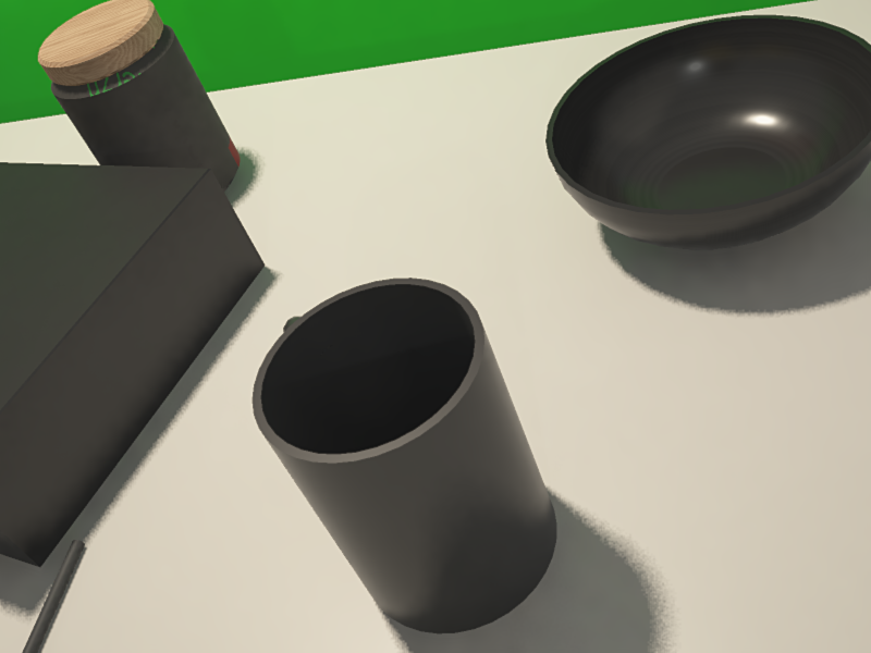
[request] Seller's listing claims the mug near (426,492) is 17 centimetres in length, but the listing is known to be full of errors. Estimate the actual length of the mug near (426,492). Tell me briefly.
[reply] The true length of the mug near (426,492), not its pixel size, is 12.4 centimetres.
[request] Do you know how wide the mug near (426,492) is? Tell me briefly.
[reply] Edge to edge, the mug near (426,492) spans 7.1 centimetres.
